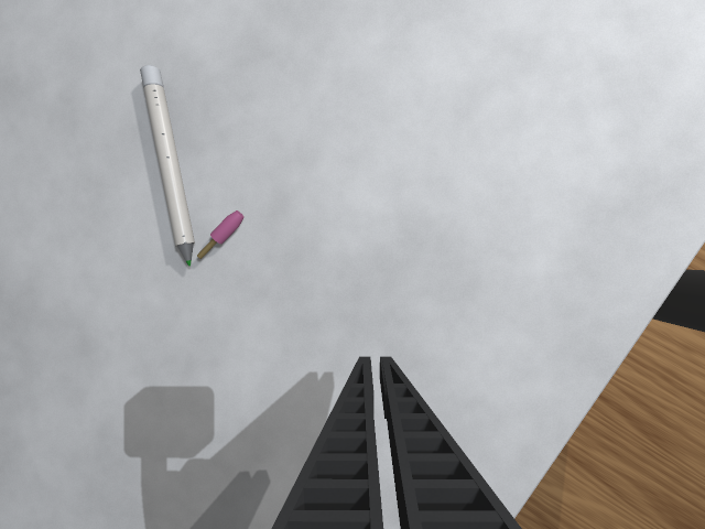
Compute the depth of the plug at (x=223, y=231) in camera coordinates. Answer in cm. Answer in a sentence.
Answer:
The plug at (x=223, y=231) is at a depth of 24.5cm.
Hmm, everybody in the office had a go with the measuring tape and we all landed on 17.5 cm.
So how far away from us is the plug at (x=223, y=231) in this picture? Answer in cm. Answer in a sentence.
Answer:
Seen from the camera, the plug at (x=223, y=231) lies at a depth of 17.5cm.
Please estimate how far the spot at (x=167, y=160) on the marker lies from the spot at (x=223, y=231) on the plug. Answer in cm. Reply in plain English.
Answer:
Straight-line distance, the spot at (x=167, y=160) on the marker to the spot at (x=223, y=231) on the plug: 4.4cm.
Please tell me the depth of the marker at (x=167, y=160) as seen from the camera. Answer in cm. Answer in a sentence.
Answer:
The z-distance from the camera to the marker at (x=167, y=160) is 17.6cm.
